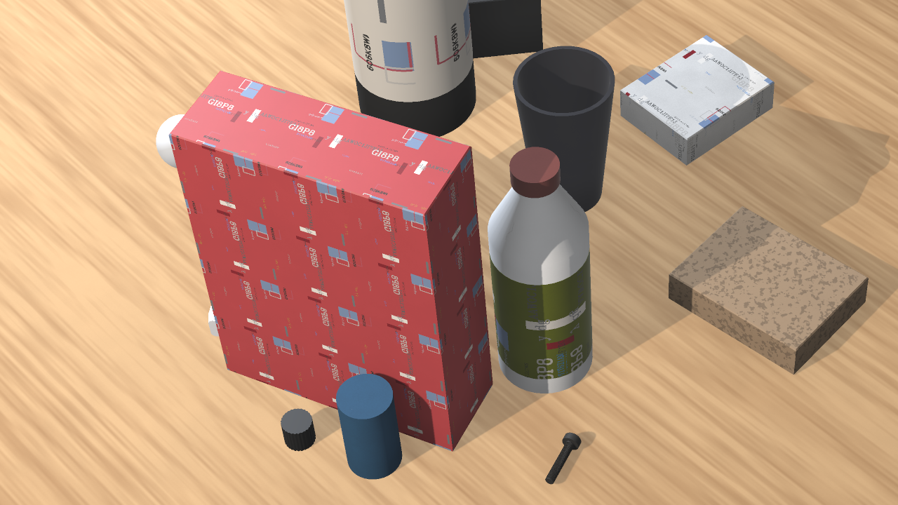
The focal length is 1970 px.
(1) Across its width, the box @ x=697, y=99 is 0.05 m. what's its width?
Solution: 0.05 m wide.
